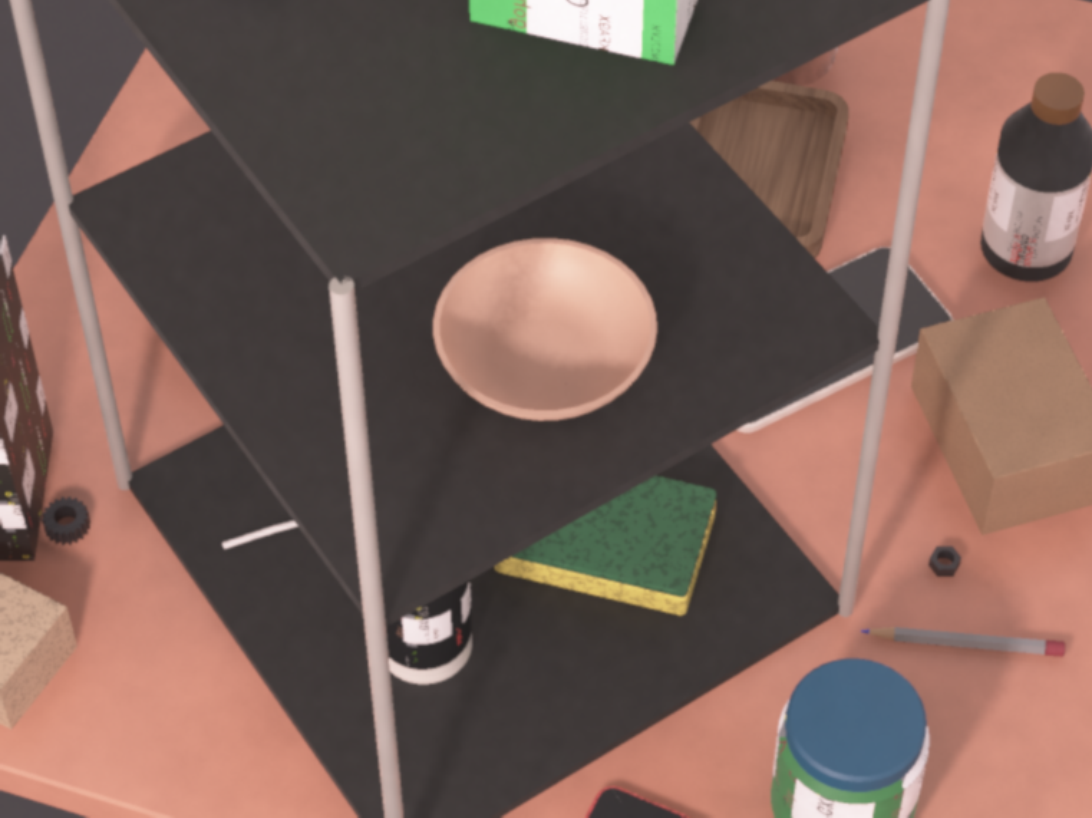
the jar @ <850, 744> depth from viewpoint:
1.4m.
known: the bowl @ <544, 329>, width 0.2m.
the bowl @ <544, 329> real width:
0.2m.
